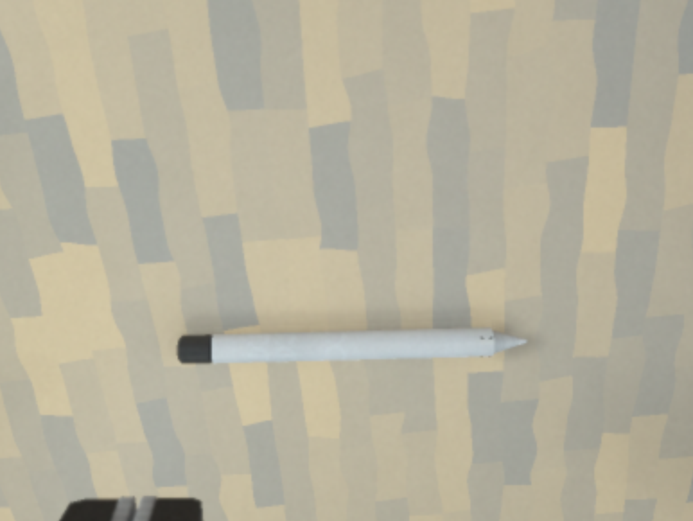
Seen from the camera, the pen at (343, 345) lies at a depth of 16.9 centimetres.
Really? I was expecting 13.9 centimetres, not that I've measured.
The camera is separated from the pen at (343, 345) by 16.9 centimetres.
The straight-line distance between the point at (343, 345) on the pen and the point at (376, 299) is 1.6 centimetres.
